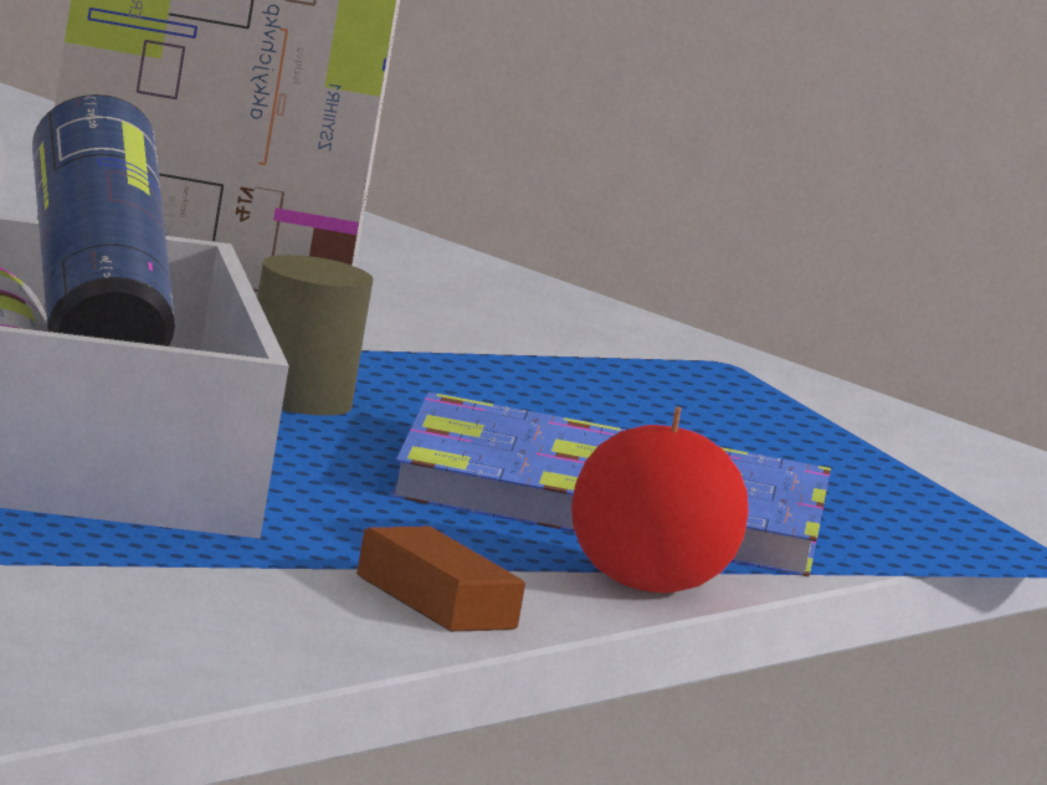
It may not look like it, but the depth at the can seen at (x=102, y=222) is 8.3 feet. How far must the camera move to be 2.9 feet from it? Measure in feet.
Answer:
That comes to 5.4 feet.
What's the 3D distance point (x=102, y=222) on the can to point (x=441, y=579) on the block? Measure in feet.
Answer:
0.7 feet
